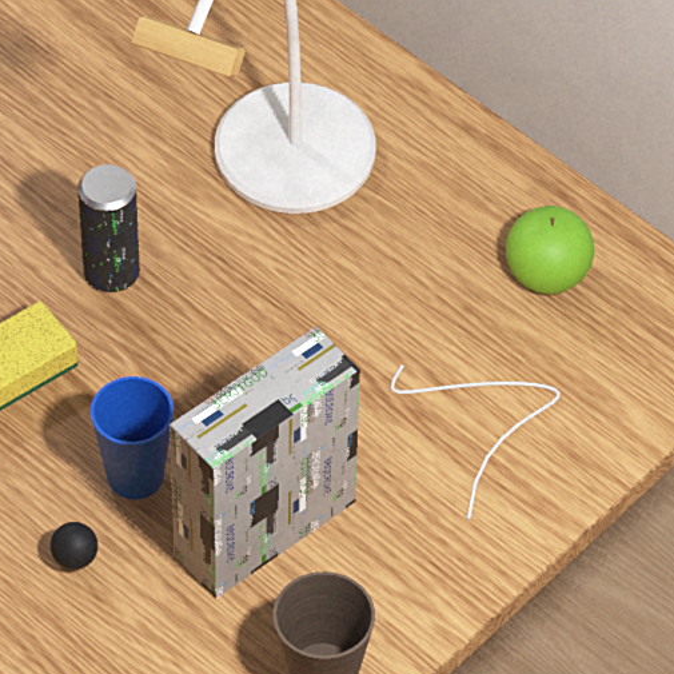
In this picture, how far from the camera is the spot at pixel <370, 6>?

The depth is 4.37 metres.

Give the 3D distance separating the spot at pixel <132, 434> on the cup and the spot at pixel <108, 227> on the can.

It comes to 0.19 metres.

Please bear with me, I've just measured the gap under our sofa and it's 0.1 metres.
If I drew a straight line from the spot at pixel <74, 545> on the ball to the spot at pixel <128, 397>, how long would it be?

Looks like 0.14 metres.

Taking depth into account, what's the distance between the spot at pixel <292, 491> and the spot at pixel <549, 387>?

That's roughly 0.3 metres.

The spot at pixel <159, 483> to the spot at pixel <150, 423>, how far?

Close to 0.06 metres.

